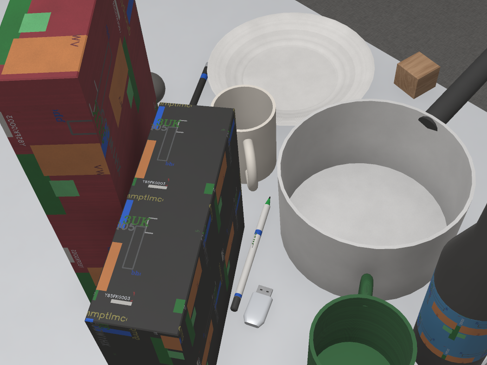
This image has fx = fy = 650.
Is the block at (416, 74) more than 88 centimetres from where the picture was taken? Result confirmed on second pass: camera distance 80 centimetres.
Nope.
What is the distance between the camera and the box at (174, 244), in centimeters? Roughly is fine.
50 centimetres.
